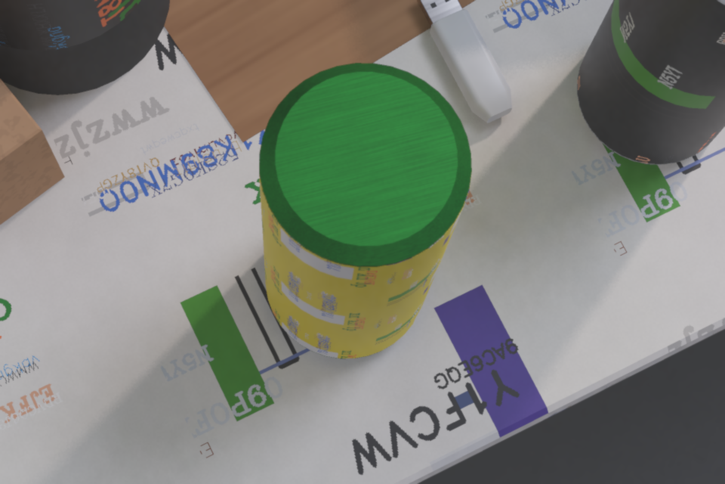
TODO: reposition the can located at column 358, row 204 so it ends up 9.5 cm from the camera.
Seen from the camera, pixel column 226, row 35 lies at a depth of 51.1 cm.
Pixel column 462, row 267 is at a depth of 49.5 cm.
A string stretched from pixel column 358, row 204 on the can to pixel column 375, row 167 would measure 1 cm.
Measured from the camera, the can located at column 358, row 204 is 35.9 cm away.
